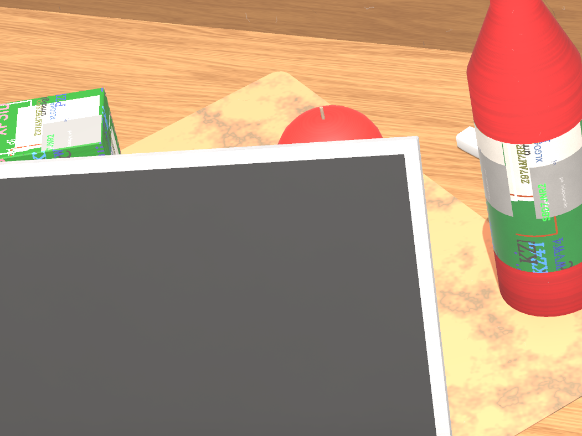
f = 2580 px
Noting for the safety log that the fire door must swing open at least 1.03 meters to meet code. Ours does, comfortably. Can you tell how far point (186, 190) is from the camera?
Around 1.64 meters

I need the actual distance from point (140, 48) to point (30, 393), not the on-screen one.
Around 0.5 meters

